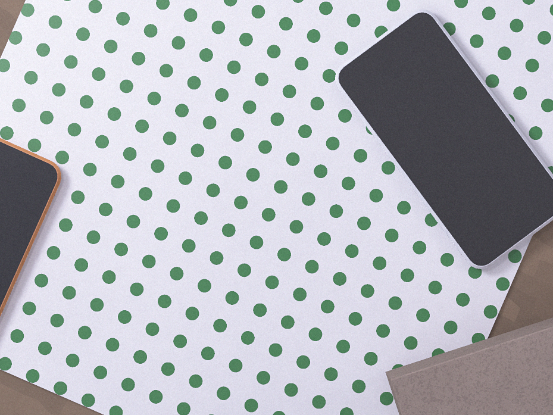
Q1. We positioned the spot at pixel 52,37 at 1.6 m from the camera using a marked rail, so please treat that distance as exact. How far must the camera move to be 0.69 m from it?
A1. 0.91 m

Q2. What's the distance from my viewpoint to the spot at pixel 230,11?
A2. 1.6 m

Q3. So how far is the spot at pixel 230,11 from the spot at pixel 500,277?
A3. 0.19 m

